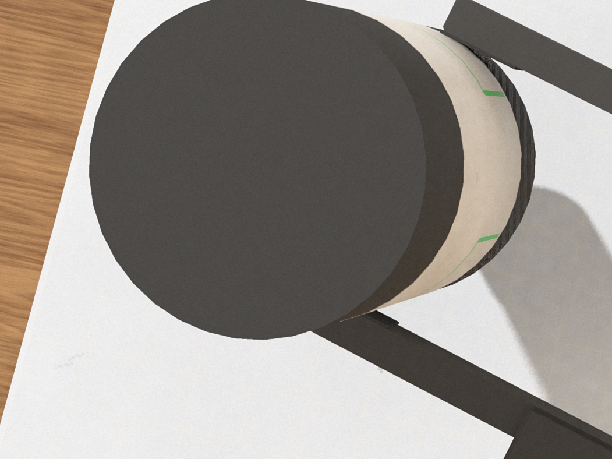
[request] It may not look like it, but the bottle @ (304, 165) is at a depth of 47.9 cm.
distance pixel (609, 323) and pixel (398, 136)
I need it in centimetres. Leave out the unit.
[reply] 25.5
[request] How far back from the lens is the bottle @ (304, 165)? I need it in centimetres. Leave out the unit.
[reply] 47.9
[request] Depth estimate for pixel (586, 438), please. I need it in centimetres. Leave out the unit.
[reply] 57.9
